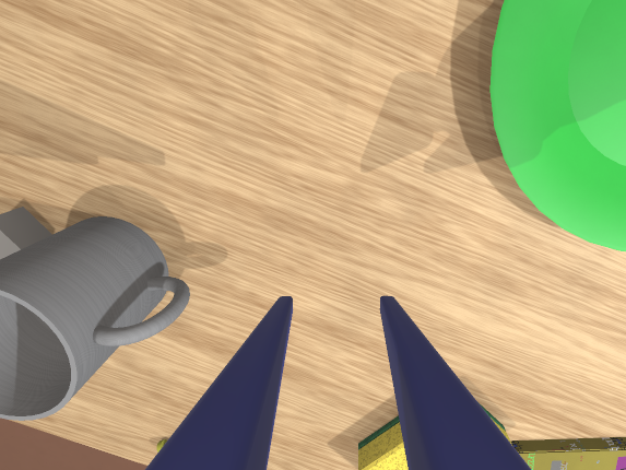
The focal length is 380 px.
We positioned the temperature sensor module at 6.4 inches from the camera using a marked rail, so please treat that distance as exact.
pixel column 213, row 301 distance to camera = 12.1 inches.
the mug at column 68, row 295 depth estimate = 8.3 inches.
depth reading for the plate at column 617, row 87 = 8.6 inches.
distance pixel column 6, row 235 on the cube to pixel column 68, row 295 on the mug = 4.1 inches.
